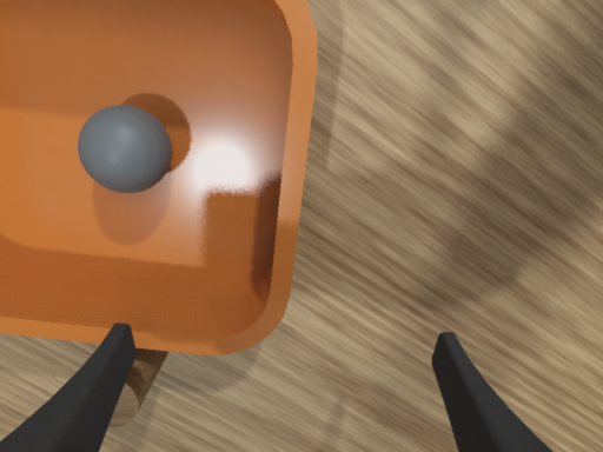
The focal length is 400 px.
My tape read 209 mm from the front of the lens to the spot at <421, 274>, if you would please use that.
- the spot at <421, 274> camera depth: 209 mm
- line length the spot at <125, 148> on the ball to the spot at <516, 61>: 166 mm
